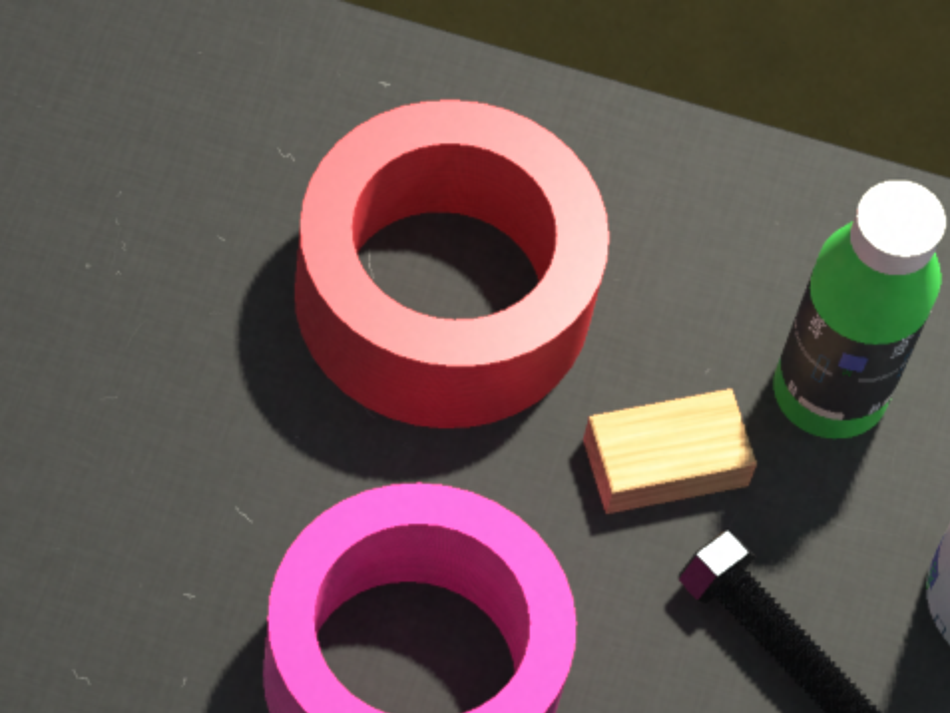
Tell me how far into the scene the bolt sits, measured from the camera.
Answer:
Maybe 45.9 inches.
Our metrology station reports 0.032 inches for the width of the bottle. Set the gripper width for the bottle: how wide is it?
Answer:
0.032 inches can't be right. It looks like about 1.7 inches.
